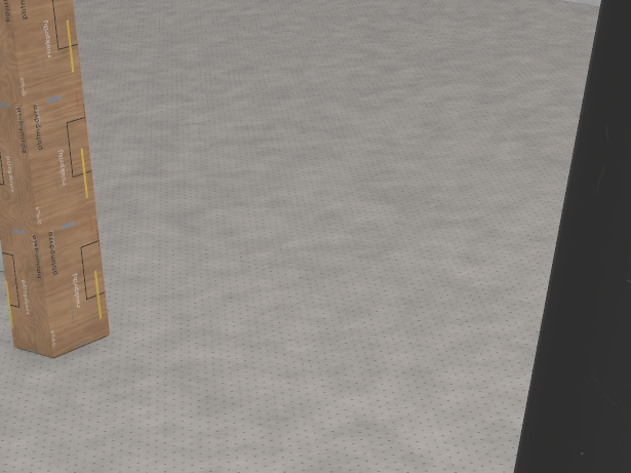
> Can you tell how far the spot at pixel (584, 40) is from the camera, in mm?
approx. 4685 mm
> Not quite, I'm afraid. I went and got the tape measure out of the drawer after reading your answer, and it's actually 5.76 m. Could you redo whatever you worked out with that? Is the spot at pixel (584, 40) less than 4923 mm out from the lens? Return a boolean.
false
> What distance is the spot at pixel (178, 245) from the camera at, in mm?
approx. 4076 mm
